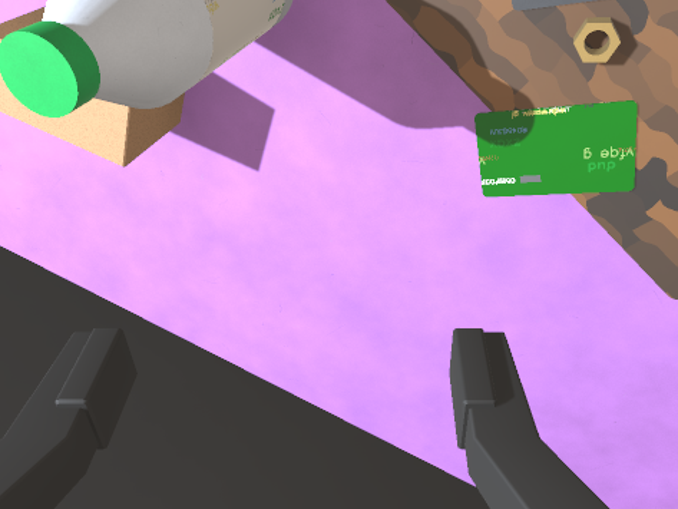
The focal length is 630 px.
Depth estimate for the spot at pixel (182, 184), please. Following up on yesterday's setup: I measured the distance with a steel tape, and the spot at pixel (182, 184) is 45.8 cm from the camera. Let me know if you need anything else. 45.8 cm
